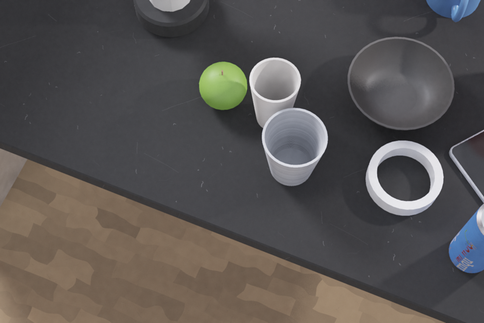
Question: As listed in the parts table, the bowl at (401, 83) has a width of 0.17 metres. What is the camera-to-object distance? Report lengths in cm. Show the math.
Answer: True size = 17.0 cm (as stated)
Edge pixels: (347, 80), (454, 86)
Apparent size = sqrt((454 - 347)^2 + (86 - 80)^2) = 107 px
Focal length ≈ 730 px
Depth = focal length * true size / apparent size = 730 * 17.0 / 107 = 116.0 cm
